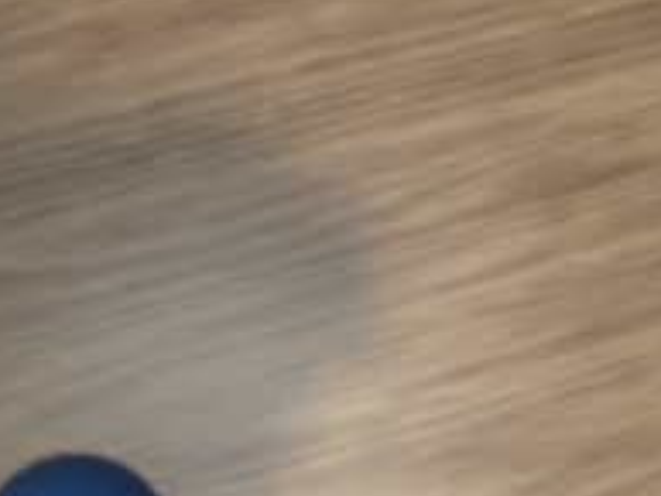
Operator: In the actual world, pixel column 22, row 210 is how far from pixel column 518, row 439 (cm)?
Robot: 12.9
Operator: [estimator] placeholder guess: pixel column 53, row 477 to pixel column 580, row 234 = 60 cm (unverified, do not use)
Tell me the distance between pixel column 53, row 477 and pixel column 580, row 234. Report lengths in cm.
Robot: 13.4
